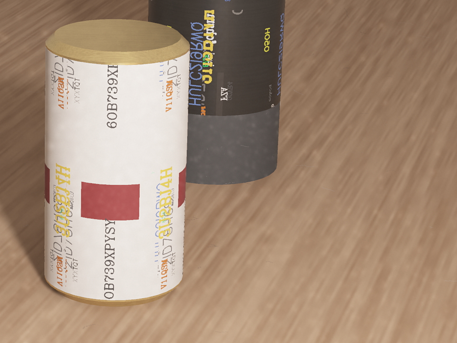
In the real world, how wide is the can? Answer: Around 65 millimetres.
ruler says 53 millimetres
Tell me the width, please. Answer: 53 millimetres.
